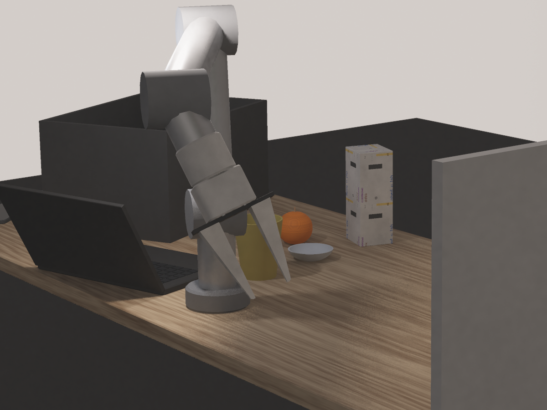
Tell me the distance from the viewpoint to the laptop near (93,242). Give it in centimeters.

282

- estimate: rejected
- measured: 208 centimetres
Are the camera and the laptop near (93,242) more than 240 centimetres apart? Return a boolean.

false

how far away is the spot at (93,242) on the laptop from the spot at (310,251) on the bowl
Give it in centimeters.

33

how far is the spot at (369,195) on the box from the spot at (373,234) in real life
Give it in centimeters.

6

